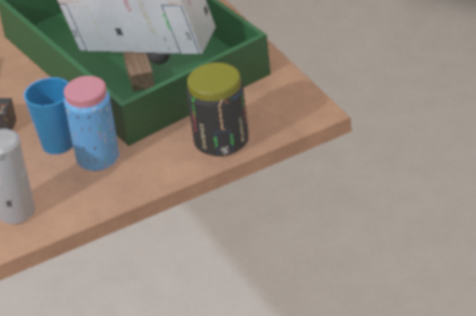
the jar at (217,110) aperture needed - 8 cm.
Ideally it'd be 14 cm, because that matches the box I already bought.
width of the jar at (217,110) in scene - 8 cm.
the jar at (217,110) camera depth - 224 cm.
